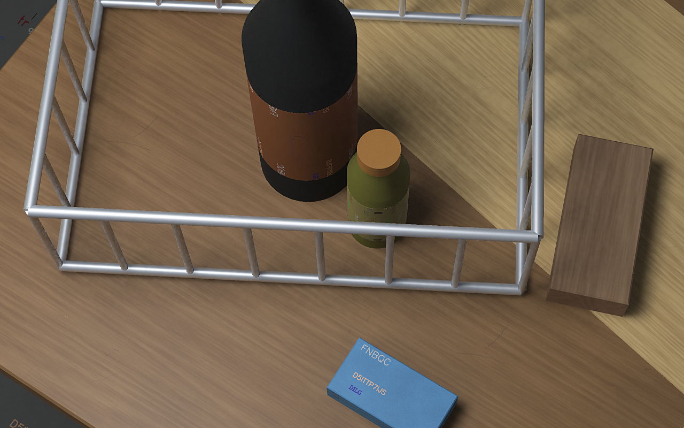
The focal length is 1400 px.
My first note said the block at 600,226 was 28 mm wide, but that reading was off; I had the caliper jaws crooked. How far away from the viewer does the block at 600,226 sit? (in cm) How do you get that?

Real size ≈ 5.8 cm
Endpoints: (561, 218), (639, 232)
Apparent size = sqrt((639 - 561)^2 + (232 - 218)^2) = 79 px
Depth = focal length * real size / apparent size = 1400 * 5.8 / 79 = 102.8 cm
